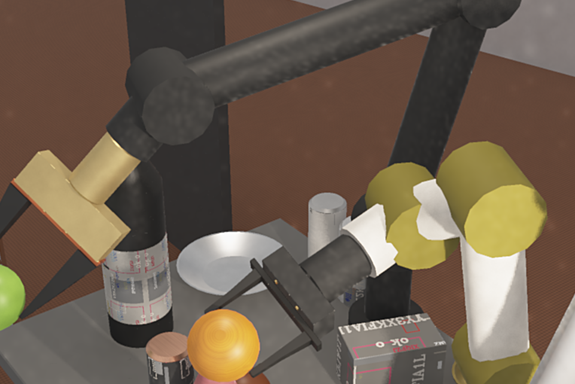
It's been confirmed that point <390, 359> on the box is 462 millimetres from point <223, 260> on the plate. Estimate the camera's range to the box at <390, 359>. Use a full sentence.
The range from the camera to the box at <390, 359> is 1492 millimetres.
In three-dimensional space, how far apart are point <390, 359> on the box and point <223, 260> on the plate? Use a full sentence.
A string stretched from point <390, 359> on the box to point <223, 260> on the plate would measure 462 millimetres.
